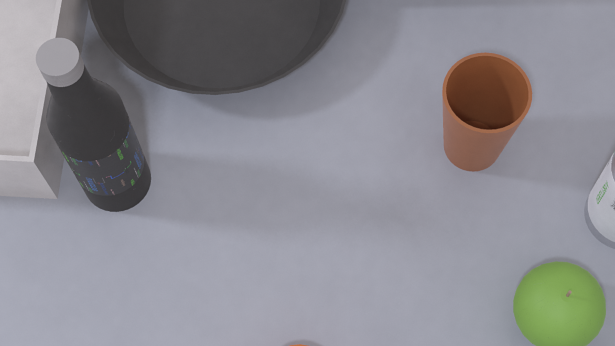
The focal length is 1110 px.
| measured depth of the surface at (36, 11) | 1049 mm |
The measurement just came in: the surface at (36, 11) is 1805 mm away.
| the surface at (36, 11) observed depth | 1805 mm |
